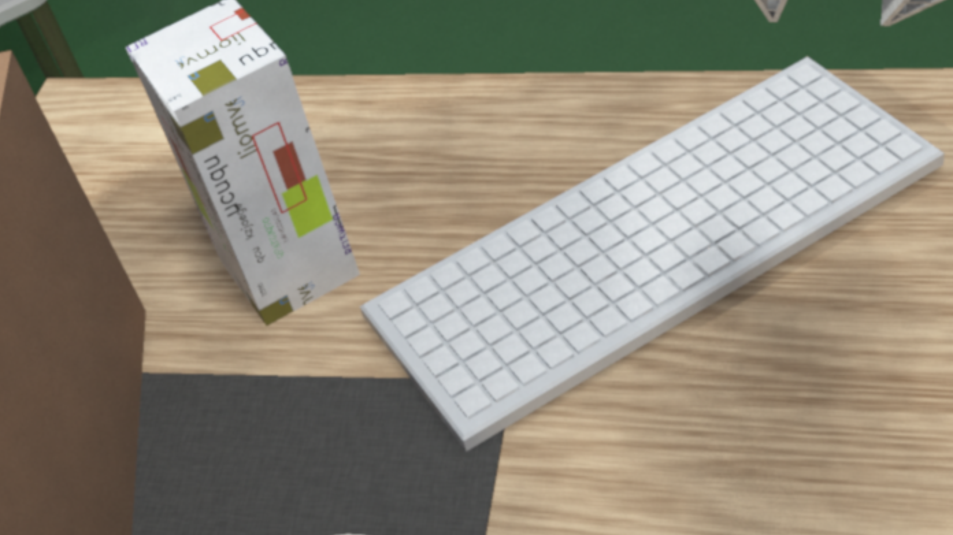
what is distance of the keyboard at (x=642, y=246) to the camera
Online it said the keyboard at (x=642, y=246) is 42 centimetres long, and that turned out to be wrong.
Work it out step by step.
Real size ≈ 35.5 cm
Endpoints: (411, 380), (872, 103)
Apparent size = sqrt((872 - 411)^2 + (380 - 103)^2) = 538 px
Focal length ≈ 1400 px
Distance = focal length * real size / apparent size = 1400 * 35.5 / 538 = 92.4 cm
